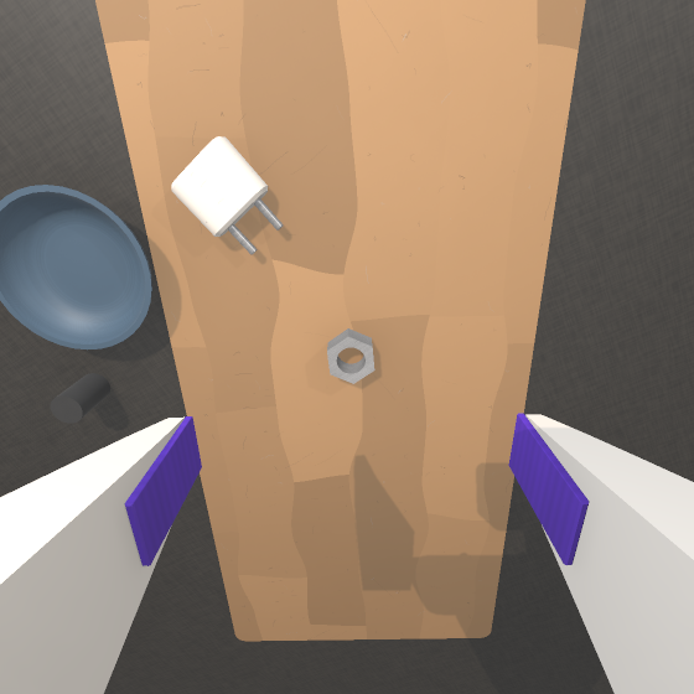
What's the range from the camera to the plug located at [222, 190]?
About 19.2 cm
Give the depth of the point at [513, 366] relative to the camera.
About 24.4 cm
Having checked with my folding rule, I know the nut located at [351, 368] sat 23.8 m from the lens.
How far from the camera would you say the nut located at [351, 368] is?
It looks closer to 23.8 cm, so I'd double-check that 23.8 m.
